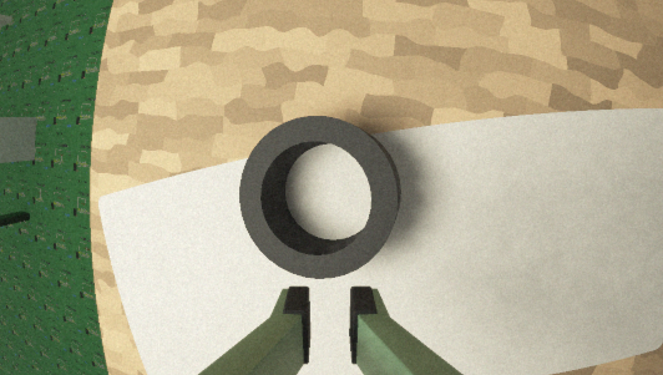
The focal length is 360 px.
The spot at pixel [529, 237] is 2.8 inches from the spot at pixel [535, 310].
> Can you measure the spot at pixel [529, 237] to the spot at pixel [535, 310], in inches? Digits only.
2.8
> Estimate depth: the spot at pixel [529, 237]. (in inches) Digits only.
10.9
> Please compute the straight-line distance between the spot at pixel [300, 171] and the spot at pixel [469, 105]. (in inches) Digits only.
6.2
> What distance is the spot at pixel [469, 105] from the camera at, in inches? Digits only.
11.1
